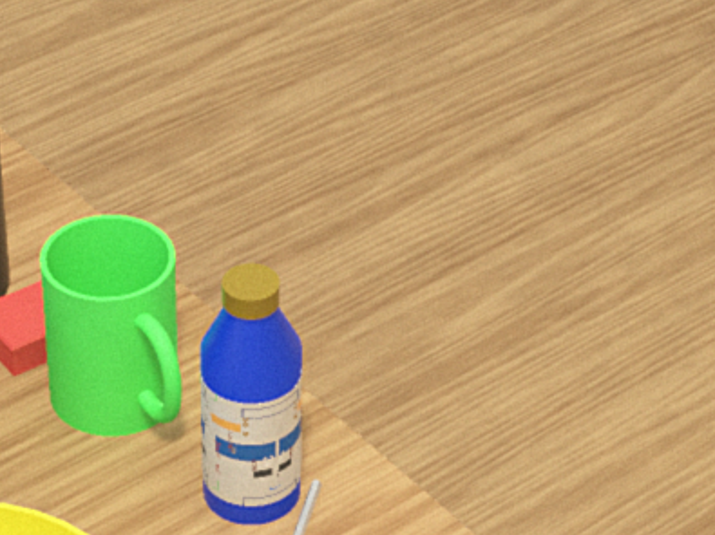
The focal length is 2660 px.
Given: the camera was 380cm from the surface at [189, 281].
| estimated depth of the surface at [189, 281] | 380cm |
